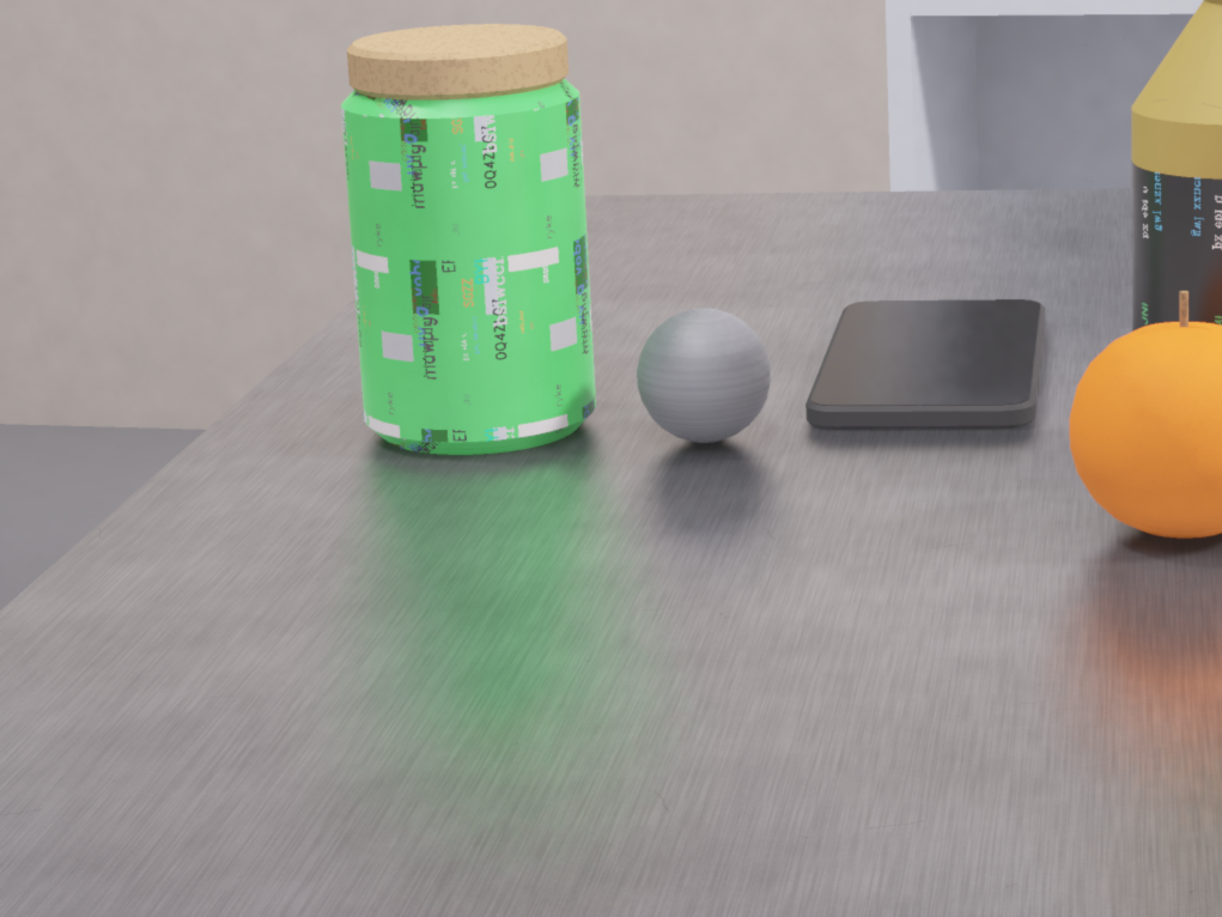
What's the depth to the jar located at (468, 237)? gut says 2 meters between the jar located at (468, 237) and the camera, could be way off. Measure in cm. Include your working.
Real size ≈ 14.2 cm
Opposite edges: (454, 25), (485, 452)
Size in the image = √((485 − 454)² + (452 − 25)²) = 428 px
Focal length ≈ 2950 px
Depth = focal length × real size / size in the image = 2950 × 14.2 / 428 = 97.9 cm
